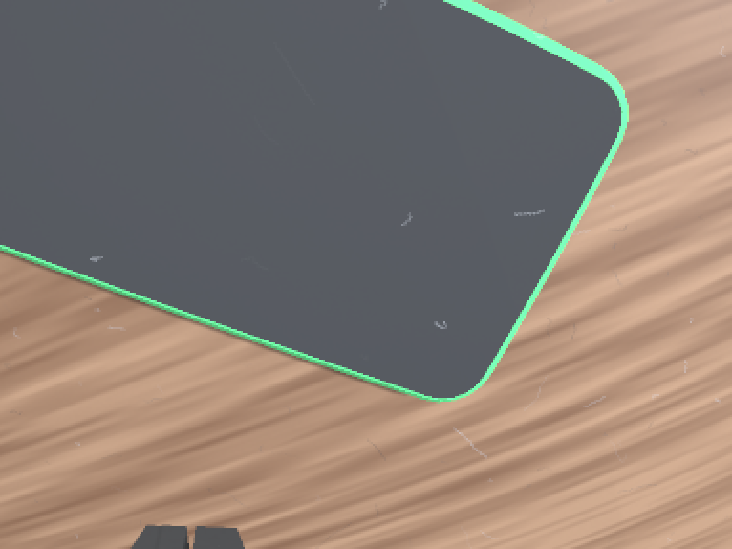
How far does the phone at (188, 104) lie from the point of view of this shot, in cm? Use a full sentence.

The camera sees the phone at (188, 104) at a depth of 12.6 cm.

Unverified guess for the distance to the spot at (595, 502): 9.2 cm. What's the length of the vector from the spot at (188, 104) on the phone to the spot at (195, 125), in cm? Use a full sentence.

A string stretched from the spot at (188, 104) on the phone to the spot at (195, 125) would measure 0.4 cm.

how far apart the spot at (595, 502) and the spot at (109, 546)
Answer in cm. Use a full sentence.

A string stretched from the spot at (595, 502) to the spot at (109, 546) would measure 12.2 cm.

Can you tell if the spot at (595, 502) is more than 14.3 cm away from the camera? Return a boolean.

true

